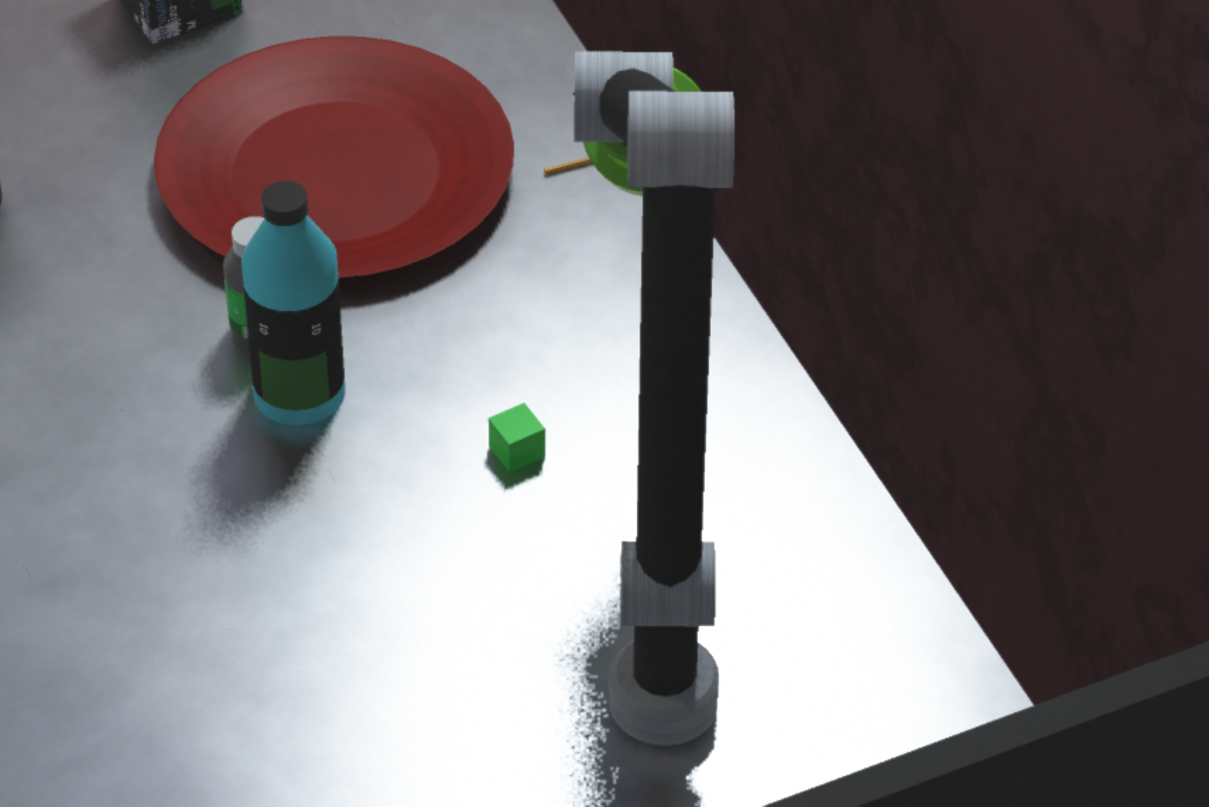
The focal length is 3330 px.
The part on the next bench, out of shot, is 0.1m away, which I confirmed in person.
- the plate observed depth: 2.5m.
